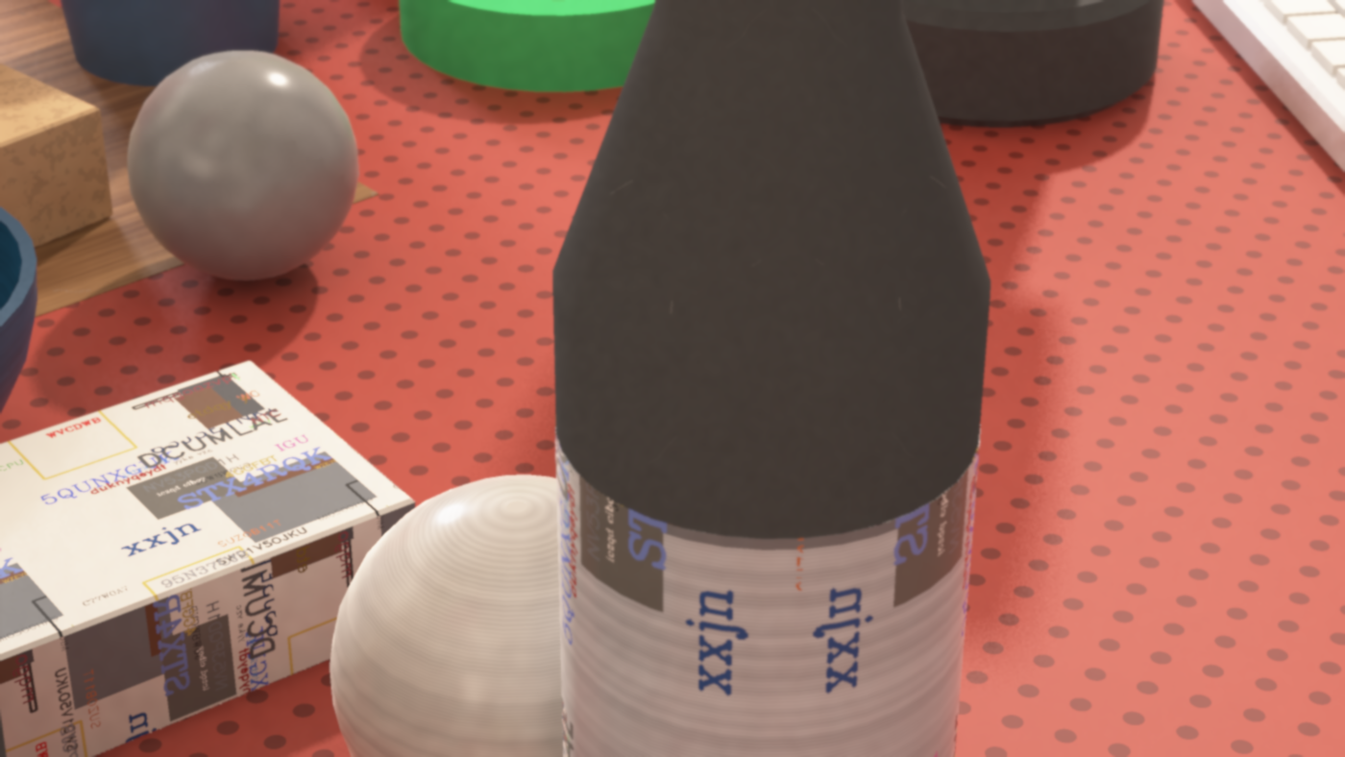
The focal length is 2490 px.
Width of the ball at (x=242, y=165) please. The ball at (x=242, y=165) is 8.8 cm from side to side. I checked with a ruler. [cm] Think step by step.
Real size = 8.8 cm (as stated)
So the width is 8.8 cm.
